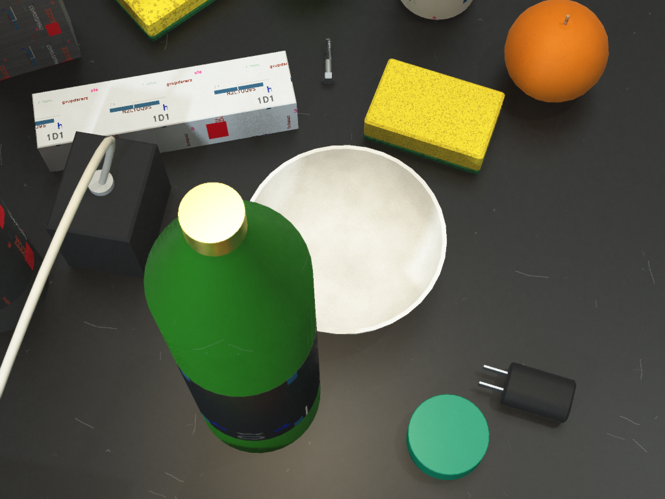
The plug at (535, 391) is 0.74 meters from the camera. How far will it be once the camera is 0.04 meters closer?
0.7 meters.

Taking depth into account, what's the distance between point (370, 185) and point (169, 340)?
Approx. 0.297 meters.

